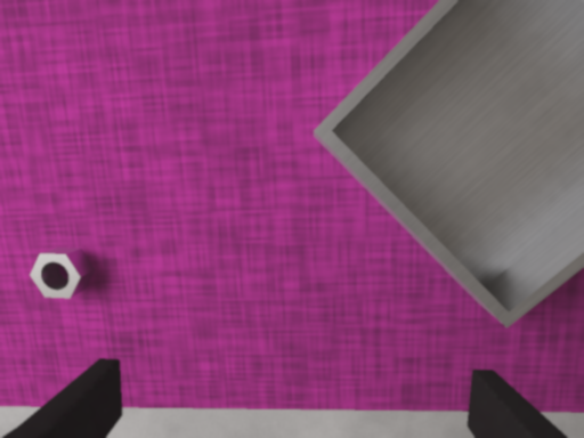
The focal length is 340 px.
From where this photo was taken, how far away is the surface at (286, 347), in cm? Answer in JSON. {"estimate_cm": 20.3}
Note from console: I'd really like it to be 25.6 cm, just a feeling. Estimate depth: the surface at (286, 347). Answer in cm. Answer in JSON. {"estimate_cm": 20.3}
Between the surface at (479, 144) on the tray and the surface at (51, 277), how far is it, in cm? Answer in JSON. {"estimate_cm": 24.8}
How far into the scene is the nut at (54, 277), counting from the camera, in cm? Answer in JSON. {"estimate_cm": 19.9}
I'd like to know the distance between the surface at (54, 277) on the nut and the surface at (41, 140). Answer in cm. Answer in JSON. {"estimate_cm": 7.9}
